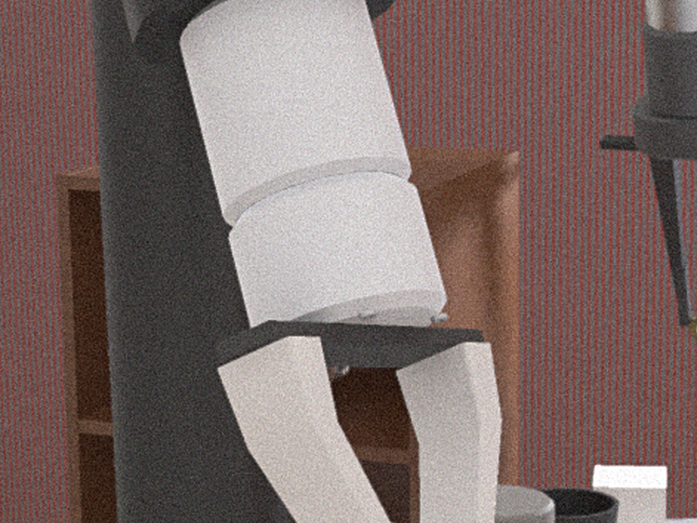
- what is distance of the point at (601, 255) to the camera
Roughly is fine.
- approximately 404 centimeters
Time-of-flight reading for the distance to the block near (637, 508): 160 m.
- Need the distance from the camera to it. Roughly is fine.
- About 155 centimeters, going by the photo. Is 160 m a typo?
